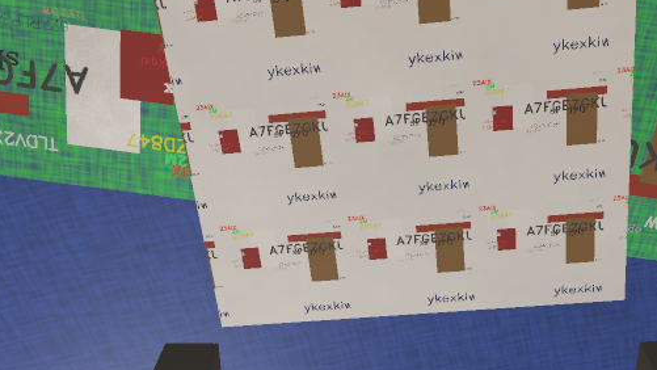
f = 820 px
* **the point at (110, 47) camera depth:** 378mm.
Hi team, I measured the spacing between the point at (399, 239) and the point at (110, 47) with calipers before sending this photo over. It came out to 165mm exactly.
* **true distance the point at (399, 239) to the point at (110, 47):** 165mm.
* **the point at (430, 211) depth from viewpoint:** 404mm.
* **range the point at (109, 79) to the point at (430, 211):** 165mm.
